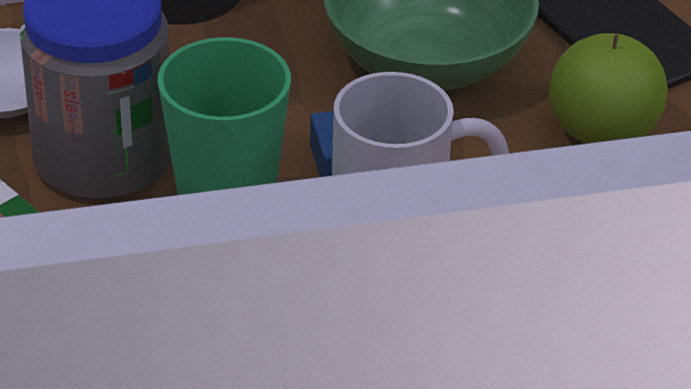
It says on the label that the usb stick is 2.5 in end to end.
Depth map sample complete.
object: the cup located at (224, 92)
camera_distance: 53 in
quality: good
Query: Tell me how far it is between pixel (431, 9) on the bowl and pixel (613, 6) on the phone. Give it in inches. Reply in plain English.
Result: I get 5.6 in.
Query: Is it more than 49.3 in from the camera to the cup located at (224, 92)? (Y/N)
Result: Y
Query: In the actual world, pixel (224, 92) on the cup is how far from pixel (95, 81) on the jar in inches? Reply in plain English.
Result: I get 3.5 in.
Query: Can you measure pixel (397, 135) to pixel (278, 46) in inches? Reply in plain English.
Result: Straight line: 8.7 in.
